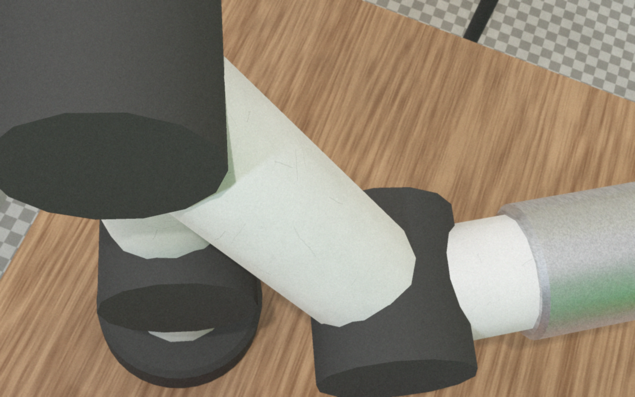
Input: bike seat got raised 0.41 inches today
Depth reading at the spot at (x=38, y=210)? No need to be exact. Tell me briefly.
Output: 58 inches.
